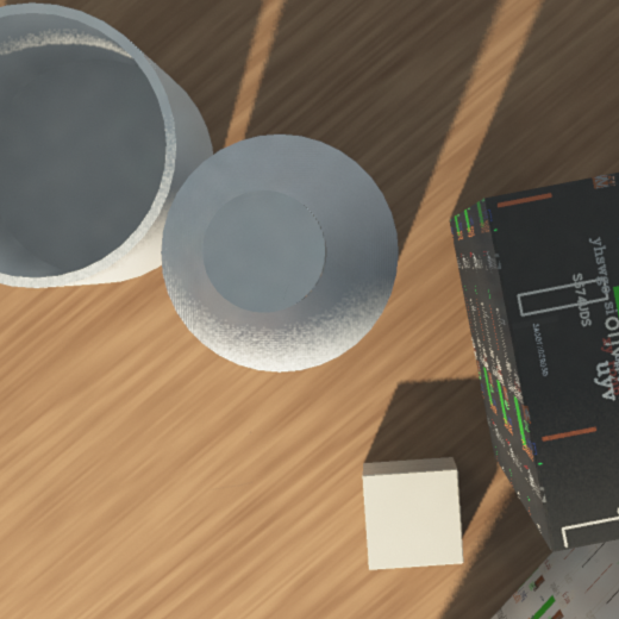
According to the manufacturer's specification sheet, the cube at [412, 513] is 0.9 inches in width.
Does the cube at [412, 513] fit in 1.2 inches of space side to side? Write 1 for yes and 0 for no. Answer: 1
